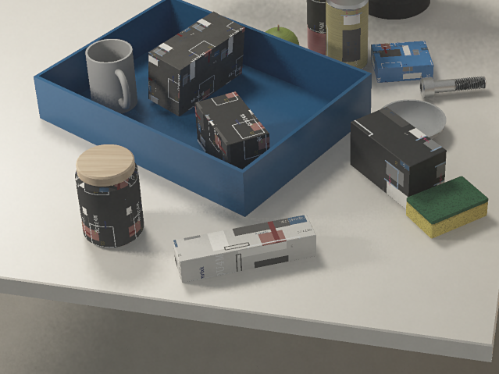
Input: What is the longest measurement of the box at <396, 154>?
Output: 0.5 ft.
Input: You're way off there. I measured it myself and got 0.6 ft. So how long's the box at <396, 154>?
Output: 0.6 ft.
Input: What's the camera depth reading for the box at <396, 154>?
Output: It's 7.1 ft away.
